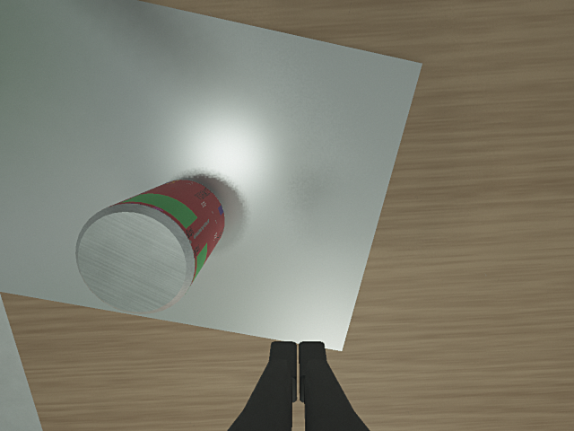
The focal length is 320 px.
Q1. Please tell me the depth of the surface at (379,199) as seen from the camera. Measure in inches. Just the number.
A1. 11.8

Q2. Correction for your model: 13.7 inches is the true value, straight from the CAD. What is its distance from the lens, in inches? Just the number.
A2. 13.7

